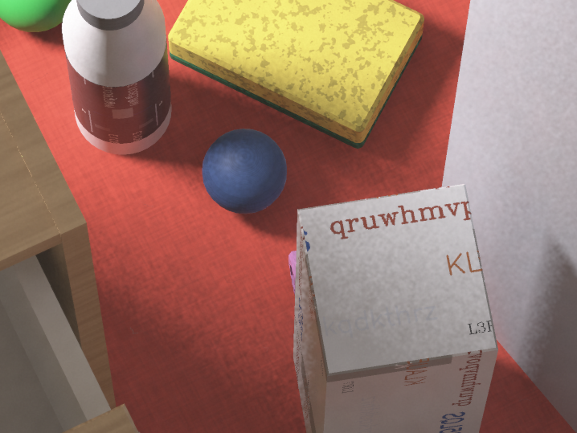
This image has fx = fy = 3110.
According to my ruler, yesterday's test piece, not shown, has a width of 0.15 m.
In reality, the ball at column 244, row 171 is 0.04 m wide.
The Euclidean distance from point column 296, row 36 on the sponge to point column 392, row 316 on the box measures 0.27 m.
